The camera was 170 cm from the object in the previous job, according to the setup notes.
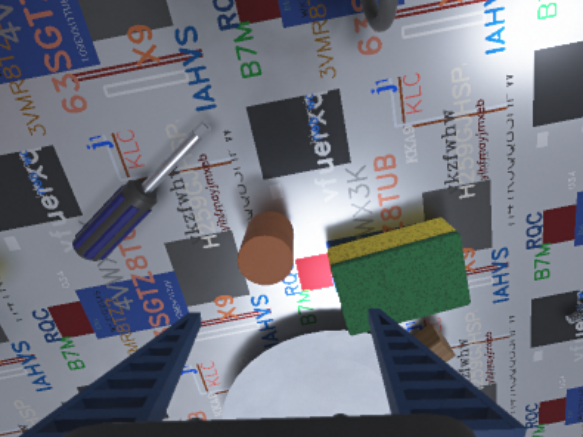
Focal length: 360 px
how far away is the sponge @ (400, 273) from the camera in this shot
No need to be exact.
roughly 27 cm
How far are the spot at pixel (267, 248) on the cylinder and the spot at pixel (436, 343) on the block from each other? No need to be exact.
roughly 18 cm
